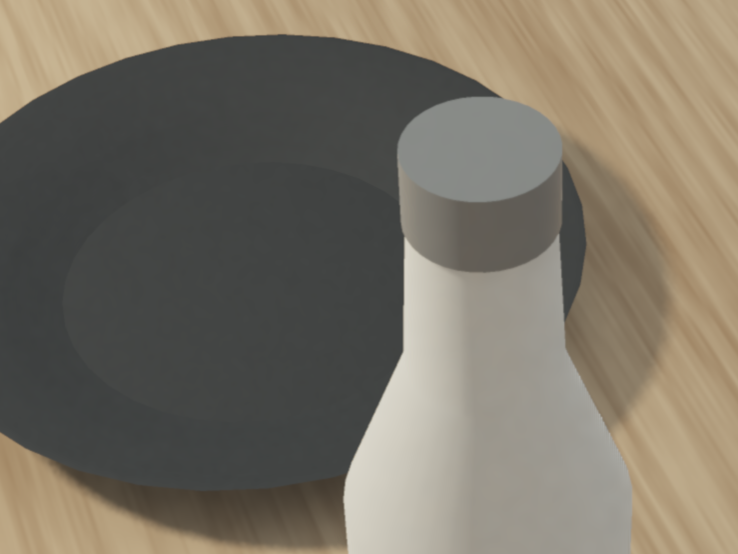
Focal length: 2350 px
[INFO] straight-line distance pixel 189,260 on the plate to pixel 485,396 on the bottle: 31.2 cm
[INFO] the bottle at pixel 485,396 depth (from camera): 44.9 cm
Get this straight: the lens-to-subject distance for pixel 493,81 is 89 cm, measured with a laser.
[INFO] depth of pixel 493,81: 89 cm
